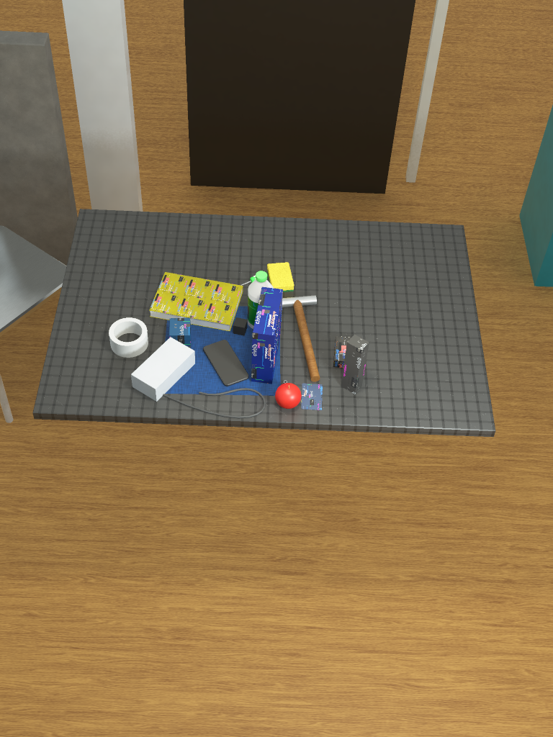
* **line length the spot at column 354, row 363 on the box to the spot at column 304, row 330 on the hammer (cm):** 24
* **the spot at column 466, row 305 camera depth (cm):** 276
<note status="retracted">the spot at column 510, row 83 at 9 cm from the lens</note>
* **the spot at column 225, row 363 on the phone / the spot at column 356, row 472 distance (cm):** 104
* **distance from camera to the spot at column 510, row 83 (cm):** 507
